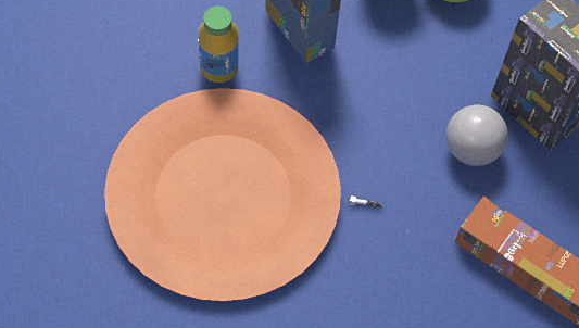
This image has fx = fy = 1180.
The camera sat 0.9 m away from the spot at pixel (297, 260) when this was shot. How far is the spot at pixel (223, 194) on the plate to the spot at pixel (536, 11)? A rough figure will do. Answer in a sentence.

Measured point to point, the spot at pixel (223, 194) on the plate and the spot at pixel (536, 11) are 0.3 m apart.

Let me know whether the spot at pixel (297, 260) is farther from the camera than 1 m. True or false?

false

